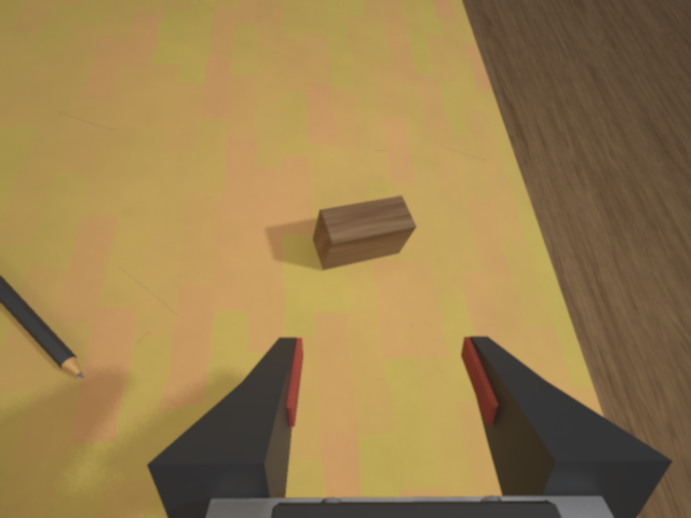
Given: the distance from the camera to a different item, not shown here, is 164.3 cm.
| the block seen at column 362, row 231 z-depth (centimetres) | 23.7 |
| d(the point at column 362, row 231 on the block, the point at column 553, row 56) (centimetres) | 229 |
